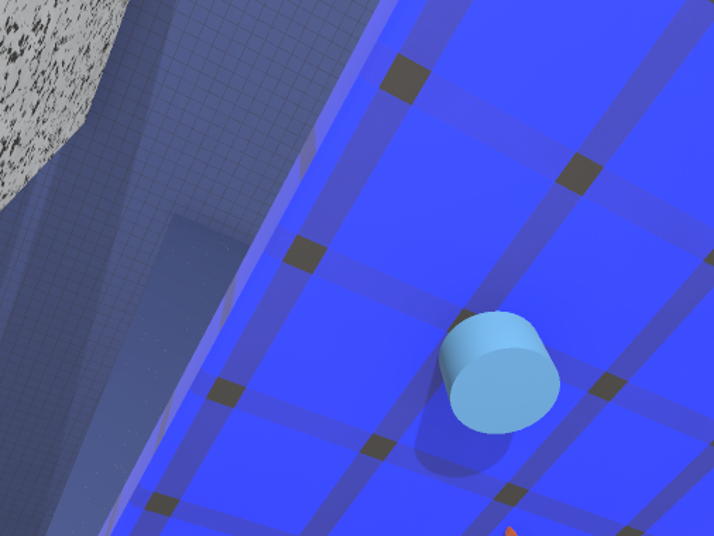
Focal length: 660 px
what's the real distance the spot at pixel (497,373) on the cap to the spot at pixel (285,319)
6.7 cm

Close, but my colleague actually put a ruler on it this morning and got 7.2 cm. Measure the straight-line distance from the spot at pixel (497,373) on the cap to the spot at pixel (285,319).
7.2 cm

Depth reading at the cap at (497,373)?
21.4 cm

